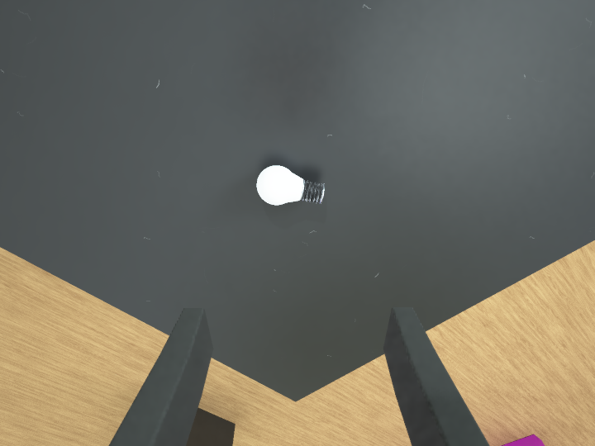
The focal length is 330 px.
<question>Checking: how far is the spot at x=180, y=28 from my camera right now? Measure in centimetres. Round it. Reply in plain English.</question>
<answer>Measured from the camera, the spot at x=180, y=28 is 21 cm away.</answer>
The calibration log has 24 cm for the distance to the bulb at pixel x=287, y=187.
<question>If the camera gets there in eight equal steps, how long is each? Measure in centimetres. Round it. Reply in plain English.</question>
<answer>That comes to 3 cm.</answer>
